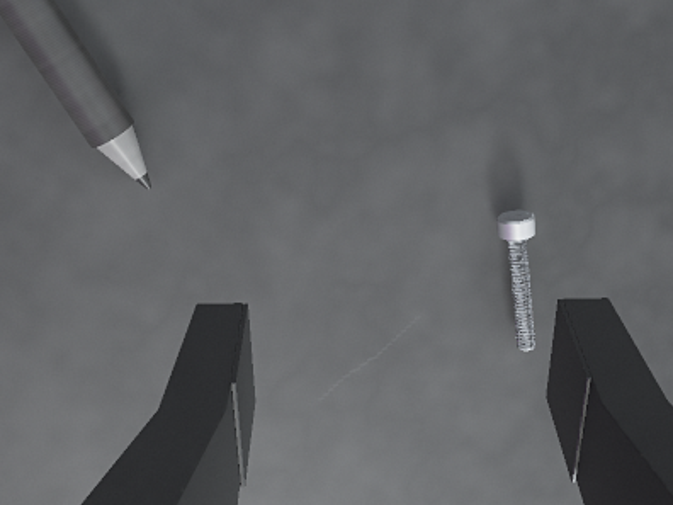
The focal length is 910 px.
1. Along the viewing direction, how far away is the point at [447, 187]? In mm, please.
228 millimeters
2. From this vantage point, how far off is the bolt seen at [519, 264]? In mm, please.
233 millimeters
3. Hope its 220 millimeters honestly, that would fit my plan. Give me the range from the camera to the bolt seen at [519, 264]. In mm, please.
233 millimeters
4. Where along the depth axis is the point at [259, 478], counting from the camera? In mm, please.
242 millimeters
